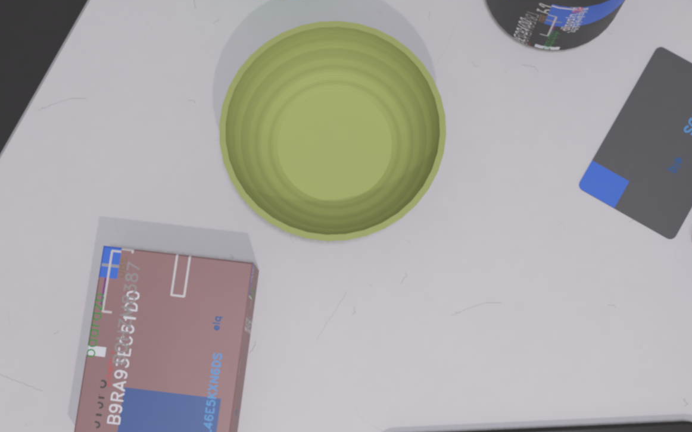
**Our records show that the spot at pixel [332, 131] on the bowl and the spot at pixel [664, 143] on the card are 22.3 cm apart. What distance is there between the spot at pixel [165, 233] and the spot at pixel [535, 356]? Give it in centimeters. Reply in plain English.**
I get 25.7 cm.

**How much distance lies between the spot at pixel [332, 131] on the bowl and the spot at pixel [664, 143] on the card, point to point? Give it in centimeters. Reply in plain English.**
You said it's 22.3 cm.

